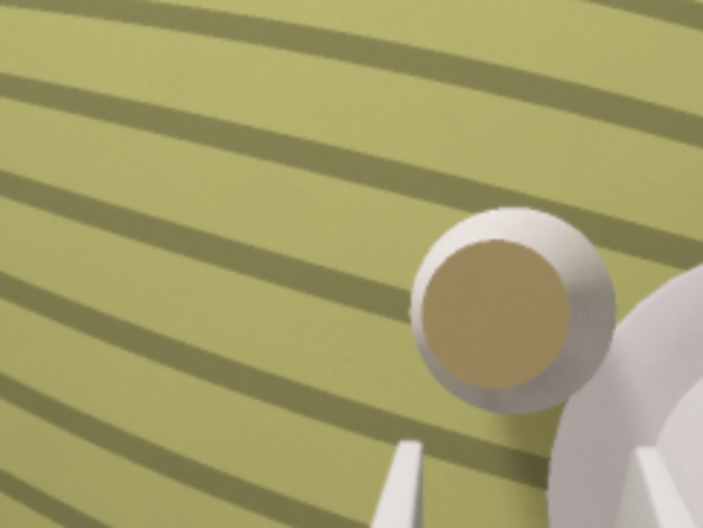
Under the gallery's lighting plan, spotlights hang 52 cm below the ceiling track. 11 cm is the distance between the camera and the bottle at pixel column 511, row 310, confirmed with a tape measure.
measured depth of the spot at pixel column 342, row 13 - 26.6 cm
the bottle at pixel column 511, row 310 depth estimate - 11 cm
